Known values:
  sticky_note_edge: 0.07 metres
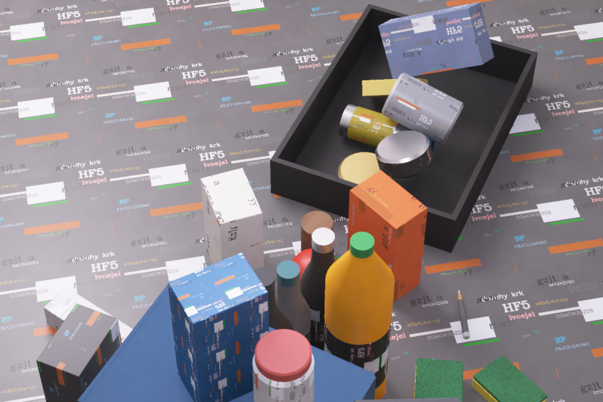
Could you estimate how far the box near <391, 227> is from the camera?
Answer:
1.92 metres
